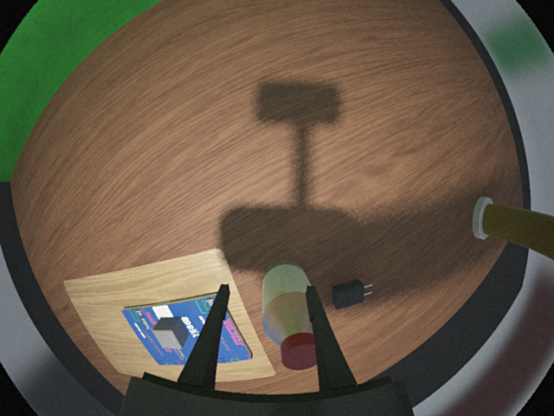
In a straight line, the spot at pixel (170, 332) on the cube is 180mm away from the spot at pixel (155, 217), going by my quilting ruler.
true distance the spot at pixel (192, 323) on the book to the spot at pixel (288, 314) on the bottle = 210mm
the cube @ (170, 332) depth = 228mm
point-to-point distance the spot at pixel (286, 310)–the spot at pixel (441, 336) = 3144mm
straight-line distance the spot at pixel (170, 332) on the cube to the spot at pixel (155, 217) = 180mm
